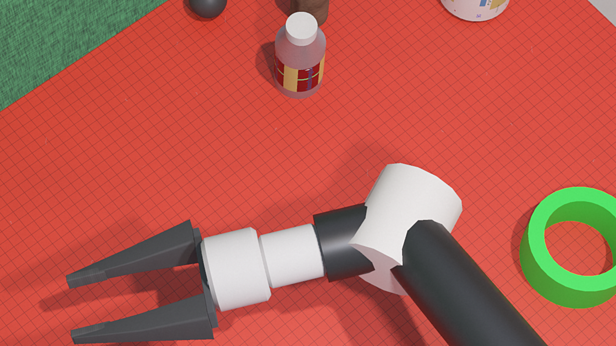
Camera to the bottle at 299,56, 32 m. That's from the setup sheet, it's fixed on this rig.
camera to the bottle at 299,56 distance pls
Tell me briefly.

It looks closer to 1.35 m, so I'd double-check that 32 m.

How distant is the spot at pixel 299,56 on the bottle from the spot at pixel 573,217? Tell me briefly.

Close to 0.31 m.

